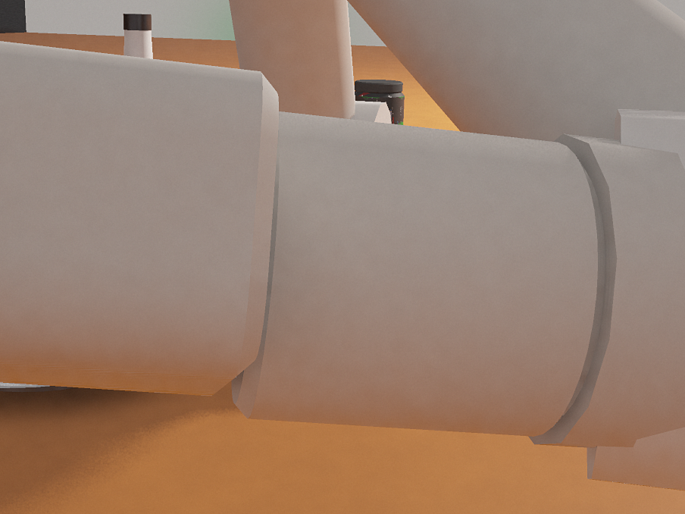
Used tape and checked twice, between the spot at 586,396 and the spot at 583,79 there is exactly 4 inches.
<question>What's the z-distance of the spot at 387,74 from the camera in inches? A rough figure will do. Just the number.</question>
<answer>133</answer>
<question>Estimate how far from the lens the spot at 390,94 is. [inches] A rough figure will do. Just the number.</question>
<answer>56</answer>
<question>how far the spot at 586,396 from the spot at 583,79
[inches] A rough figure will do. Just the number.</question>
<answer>4</answer>
